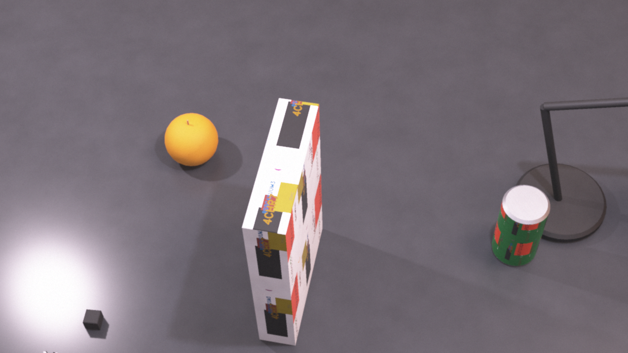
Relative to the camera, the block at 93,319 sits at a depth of 135 cm.
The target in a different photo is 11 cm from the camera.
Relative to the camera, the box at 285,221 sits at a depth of 111 cm.
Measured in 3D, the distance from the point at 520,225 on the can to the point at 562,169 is 21 cm.
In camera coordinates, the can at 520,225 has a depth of 131 cm.
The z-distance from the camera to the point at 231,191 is 150 cm.
